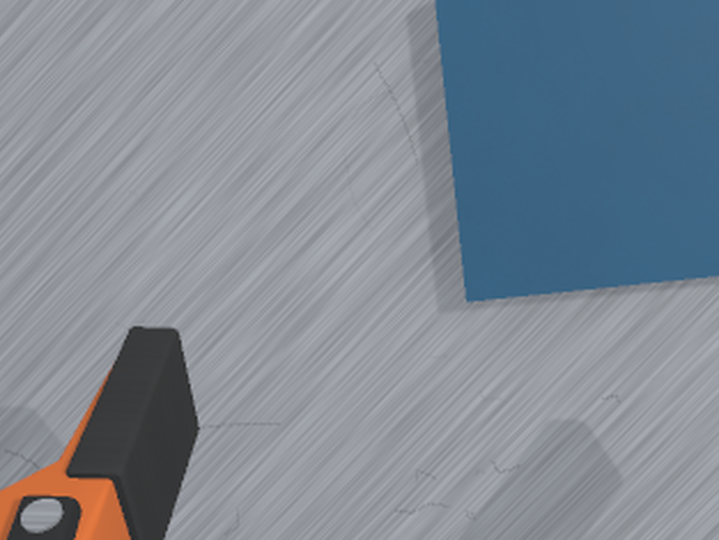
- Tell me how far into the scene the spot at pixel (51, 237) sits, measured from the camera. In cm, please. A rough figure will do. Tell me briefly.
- The spot at pixel (51, 237) has a depth from the camera of 20 centimetres.
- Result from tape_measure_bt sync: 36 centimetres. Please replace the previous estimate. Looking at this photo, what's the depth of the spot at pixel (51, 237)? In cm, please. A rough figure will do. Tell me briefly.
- Along the camera's viewing axis, the spot at pixel (51, 237) is 36 centimetres out.
